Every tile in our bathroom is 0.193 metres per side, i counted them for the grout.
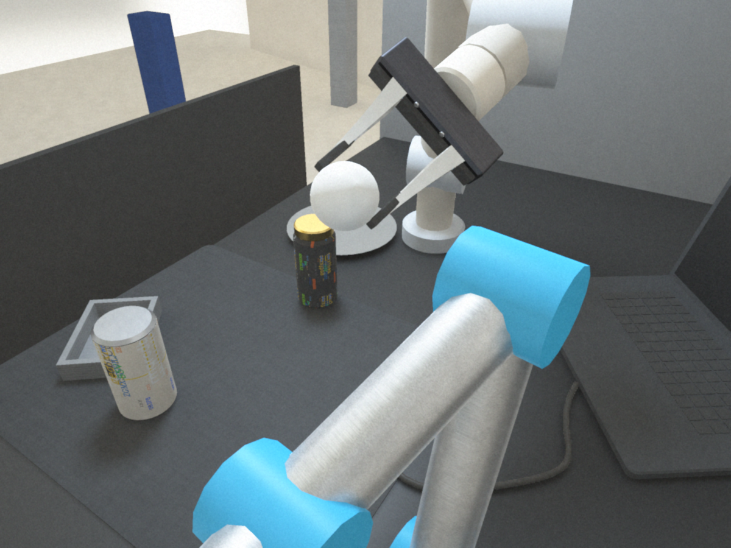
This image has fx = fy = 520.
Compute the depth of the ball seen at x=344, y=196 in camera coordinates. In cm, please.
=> 40.3cm.
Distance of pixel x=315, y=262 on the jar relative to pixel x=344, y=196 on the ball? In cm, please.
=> 33cm.
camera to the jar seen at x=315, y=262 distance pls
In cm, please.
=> 72.6cm.
